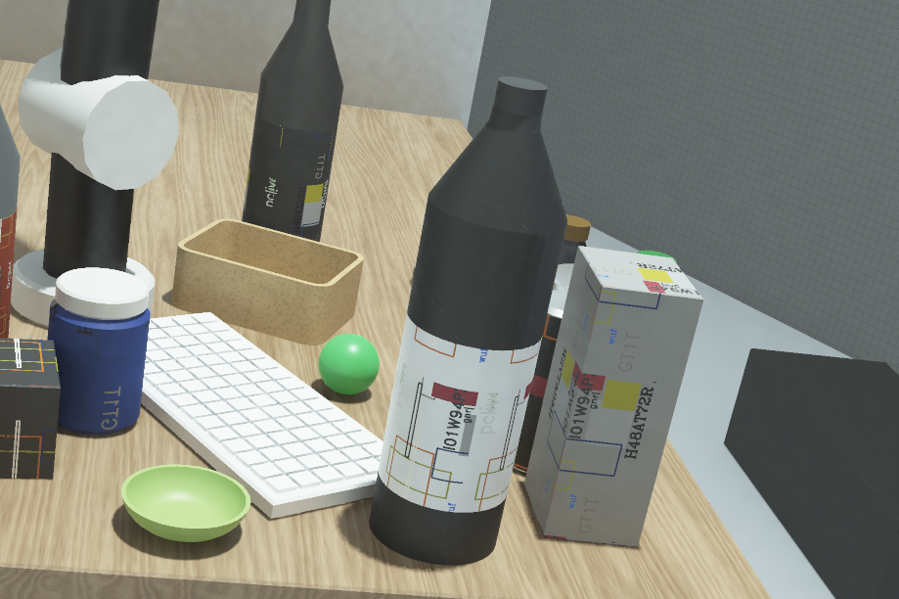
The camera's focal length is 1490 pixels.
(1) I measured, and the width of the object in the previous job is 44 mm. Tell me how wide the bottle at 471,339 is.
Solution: 85 mm or so.
